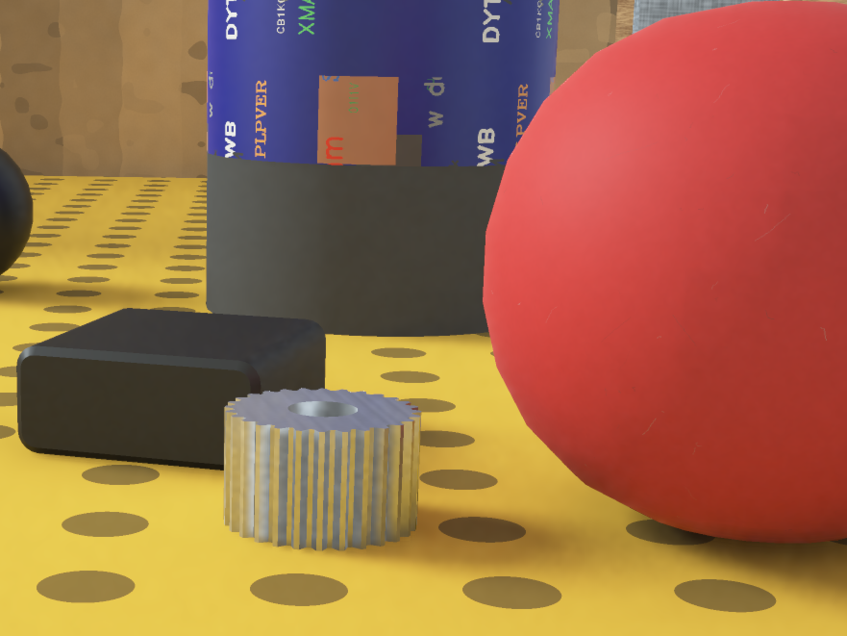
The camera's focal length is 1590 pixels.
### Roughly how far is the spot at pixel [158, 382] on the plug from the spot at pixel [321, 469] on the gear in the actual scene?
50 mm

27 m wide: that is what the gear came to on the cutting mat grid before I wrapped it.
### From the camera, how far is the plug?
254 mm

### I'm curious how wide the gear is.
That 27 m doesn't fit this picture. I'd estimate 27 mm.

